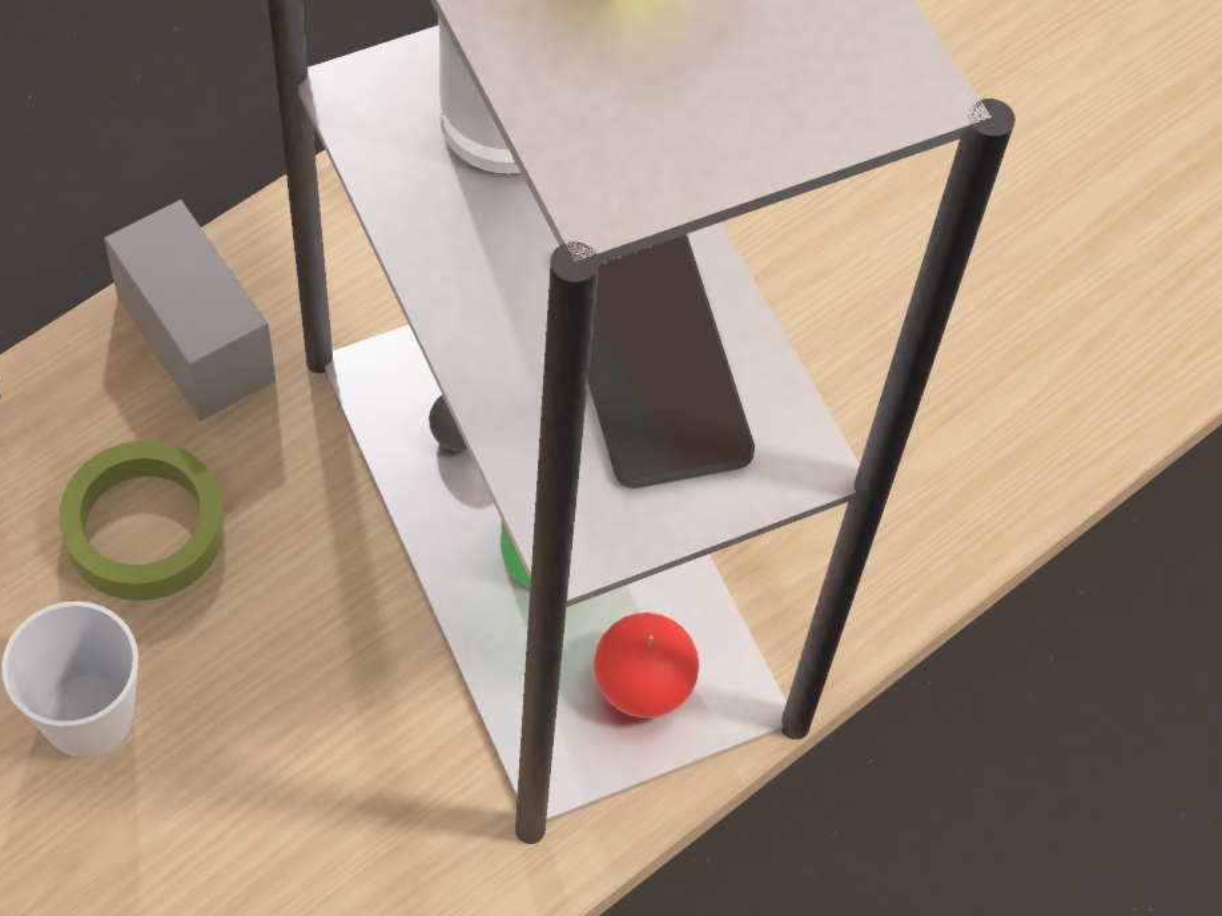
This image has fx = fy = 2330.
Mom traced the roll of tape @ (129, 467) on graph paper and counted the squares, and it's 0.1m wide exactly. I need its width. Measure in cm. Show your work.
True size = 10.0 cm, as given
So the width is 10.0 cm.
